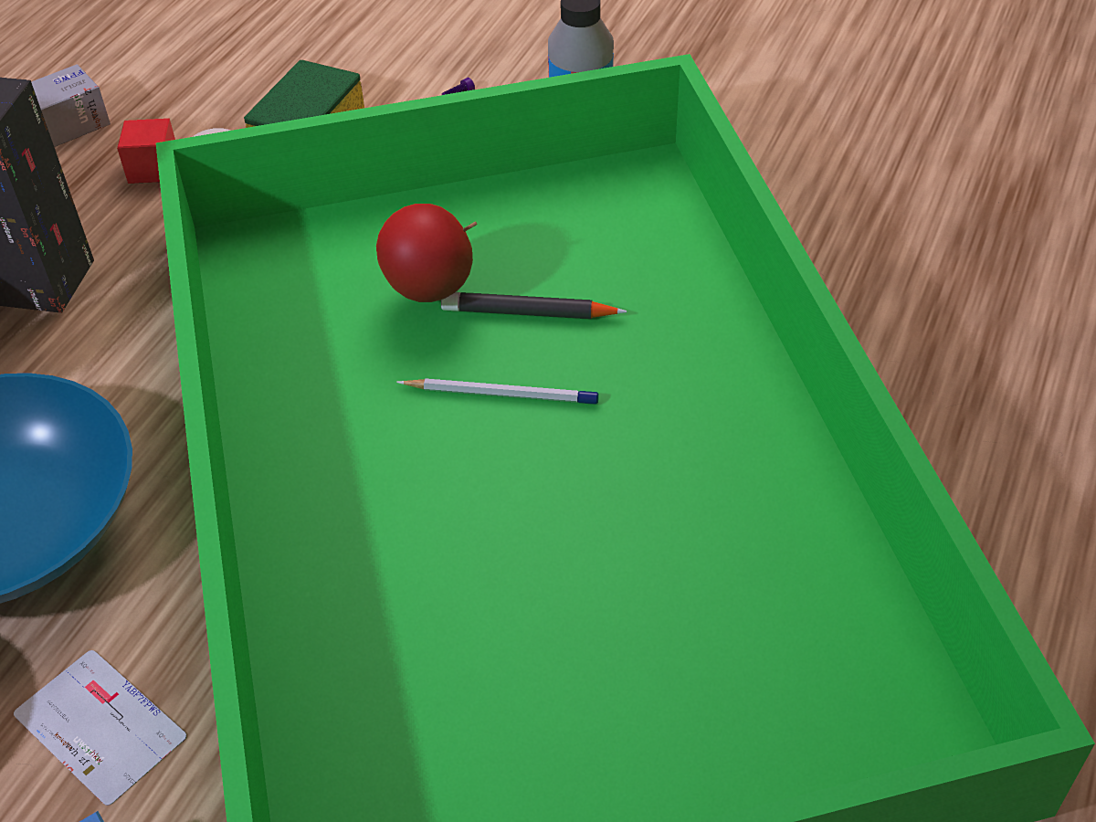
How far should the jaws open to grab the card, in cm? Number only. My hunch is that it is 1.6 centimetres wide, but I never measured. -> 5.4
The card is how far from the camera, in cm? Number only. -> 74.4
